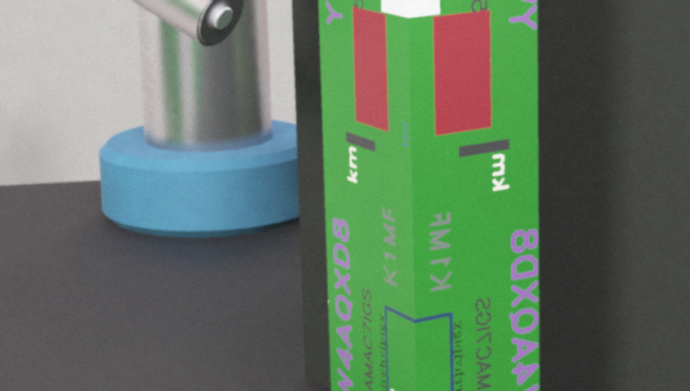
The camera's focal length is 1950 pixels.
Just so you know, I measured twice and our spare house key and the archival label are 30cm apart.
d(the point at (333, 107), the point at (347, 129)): 0.9cm.
